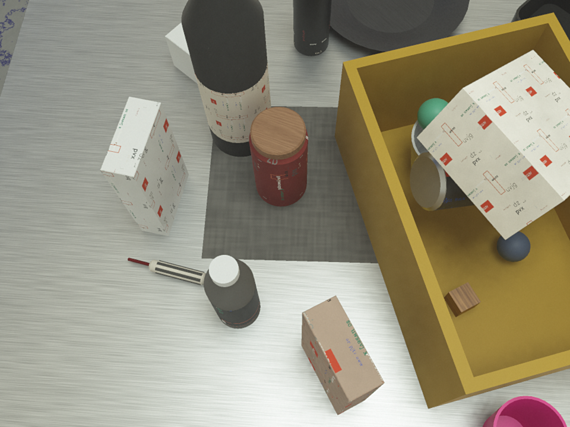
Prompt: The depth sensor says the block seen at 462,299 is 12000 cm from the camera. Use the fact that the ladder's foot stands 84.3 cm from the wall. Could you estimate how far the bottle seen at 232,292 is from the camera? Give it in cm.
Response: Approximately 61.5 cm

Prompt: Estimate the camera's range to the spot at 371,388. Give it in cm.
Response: Approximately 53.2 cm

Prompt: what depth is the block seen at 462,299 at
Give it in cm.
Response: Roughly 71.1 cm. The 12000 cm figure must have the wrong number or unit.

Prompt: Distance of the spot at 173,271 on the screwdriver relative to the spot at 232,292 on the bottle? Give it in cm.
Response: Approximately 15.9 cm

